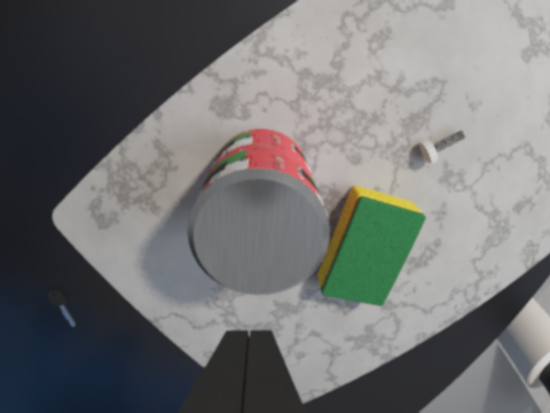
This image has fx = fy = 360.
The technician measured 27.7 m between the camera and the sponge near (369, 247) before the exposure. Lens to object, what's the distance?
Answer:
I think there's been a mix-up: it looks like 27.7 centimeters, not 27.7 m.
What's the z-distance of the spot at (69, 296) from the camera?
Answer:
33 centimeters
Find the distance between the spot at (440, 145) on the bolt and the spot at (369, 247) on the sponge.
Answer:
9.9 centimeters
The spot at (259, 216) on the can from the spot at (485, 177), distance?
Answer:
22.7 centimeters
